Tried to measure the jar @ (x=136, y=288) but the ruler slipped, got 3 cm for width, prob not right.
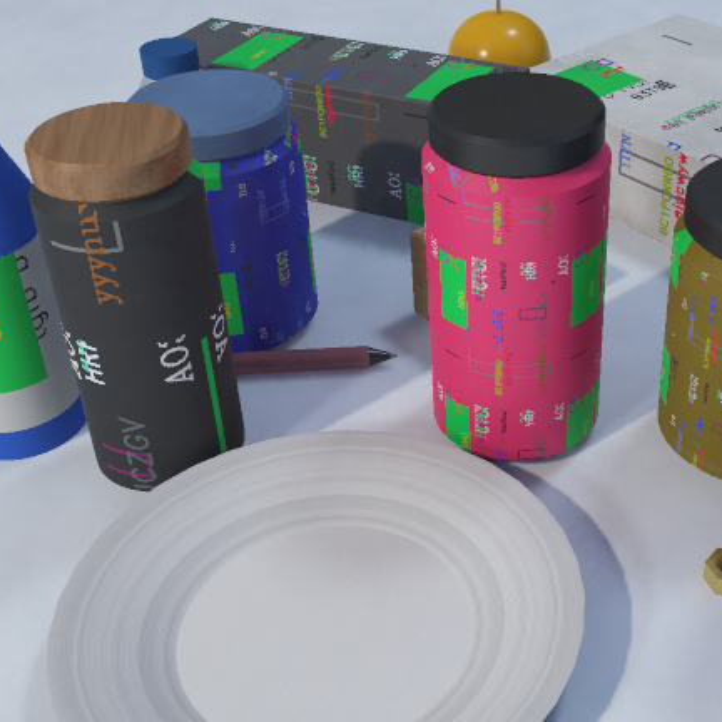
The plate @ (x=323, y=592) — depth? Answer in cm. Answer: 43 cm or so.
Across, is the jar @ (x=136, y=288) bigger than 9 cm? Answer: Nope.
